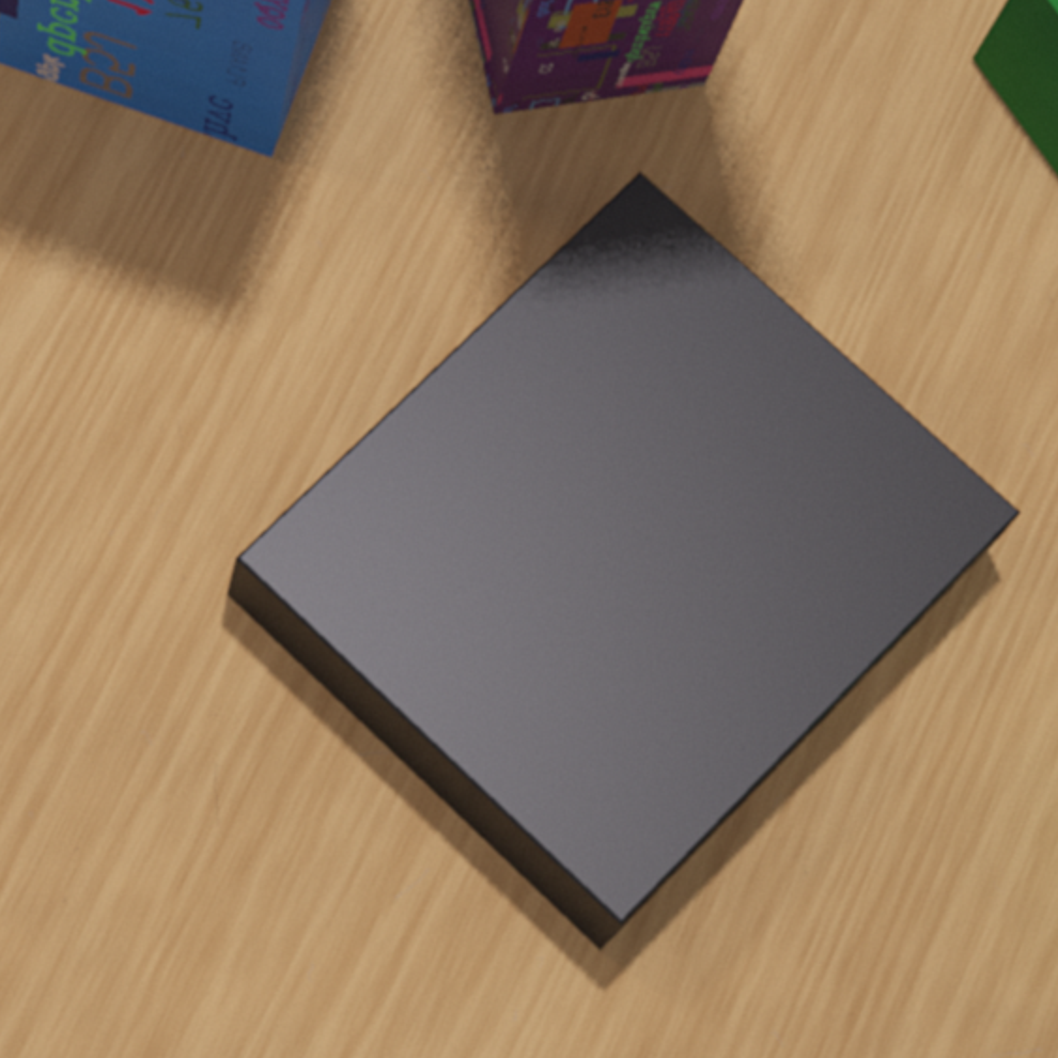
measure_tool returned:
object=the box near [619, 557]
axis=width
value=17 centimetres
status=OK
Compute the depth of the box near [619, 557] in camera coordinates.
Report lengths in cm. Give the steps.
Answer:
True size ≈ 17.0 cm (from the question)
Edge pixels: (407, 766), (823, 337)
Size in the image = √((823 − 407)² + (766 − 337)²) = 598 px
Focal length ≈ 3730 px
Depth = focal length × true size ÷ size in the image = 3730 × 17.0 ÷ 598 = 106.0 cm
